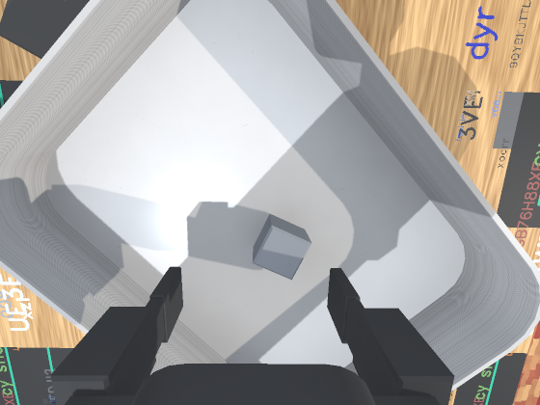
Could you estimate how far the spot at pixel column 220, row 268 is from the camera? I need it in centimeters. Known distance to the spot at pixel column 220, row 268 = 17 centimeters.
17 cm.

